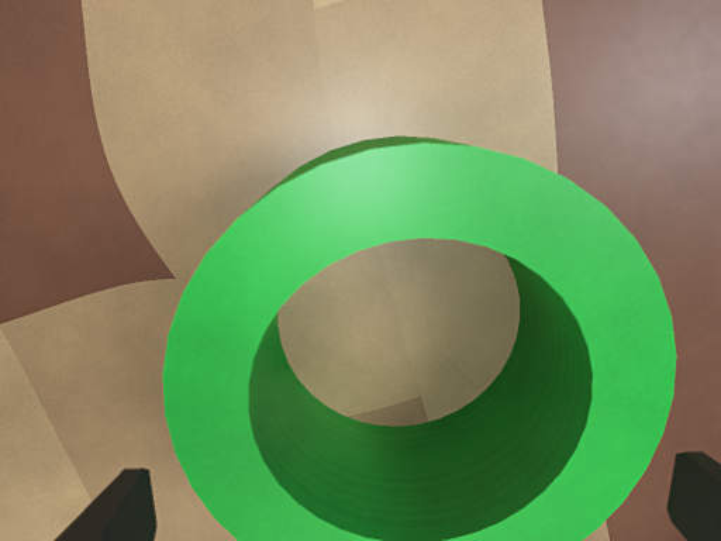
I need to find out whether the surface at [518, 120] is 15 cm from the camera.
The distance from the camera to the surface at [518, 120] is 13.8 cm.
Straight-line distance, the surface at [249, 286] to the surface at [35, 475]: 13 cm.
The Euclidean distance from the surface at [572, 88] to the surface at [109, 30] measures 12.5 cm.
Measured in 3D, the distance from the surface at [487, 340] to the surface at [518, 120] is 6.7 cm.
